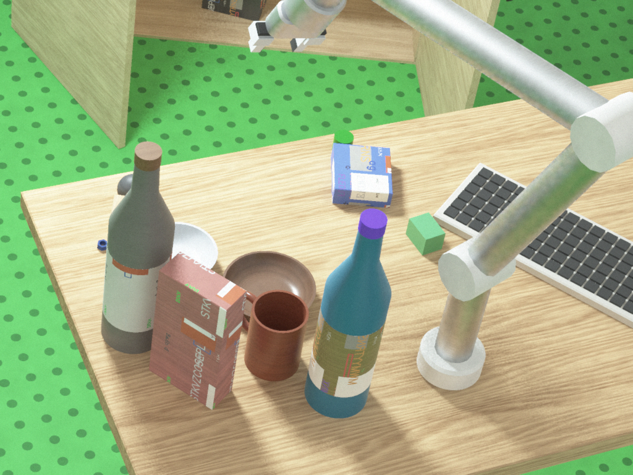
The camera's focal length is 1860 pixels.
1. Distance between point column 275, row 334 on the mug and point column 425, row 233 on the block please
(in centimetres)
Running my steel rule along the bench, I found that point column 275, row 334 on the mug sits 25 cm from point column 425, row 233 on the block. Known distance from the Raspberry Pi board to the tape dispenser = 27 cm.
25
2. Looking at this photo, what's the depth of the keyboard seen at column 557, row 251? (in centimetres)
191
